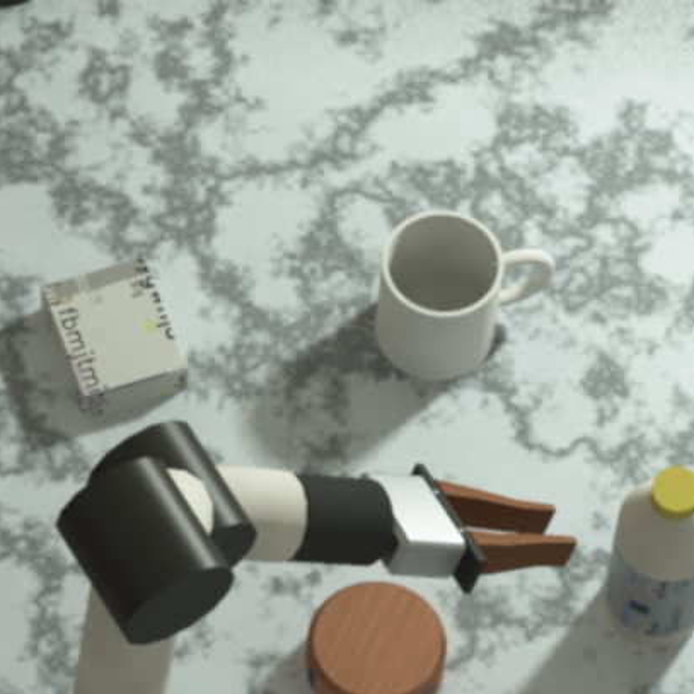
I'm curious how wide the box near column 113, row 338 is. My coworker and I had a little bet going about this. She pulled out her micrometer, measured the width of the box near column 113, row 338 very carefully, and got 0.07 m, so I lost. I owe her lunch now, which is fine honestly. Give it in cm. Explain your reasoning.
Actual size ≈ 7.0 cm (as stated)
No estimate is needed, so the answer is 7.0 cm.
